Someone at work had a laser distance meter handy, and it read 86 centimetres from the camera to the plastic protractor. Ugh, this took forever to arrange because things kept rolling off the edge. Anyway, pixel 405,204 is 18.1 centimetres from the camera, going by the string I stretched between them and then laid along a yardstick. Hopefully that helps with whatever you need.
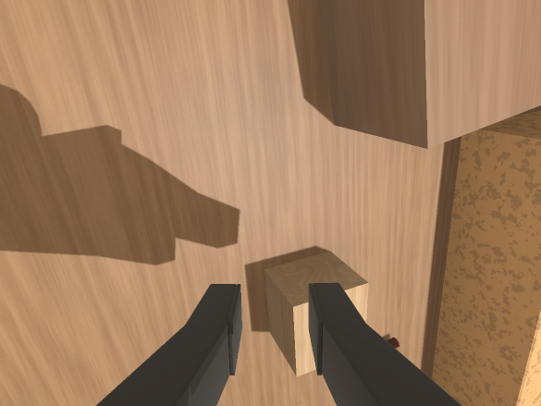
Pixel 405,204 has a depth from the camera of 18.1 centimetres.
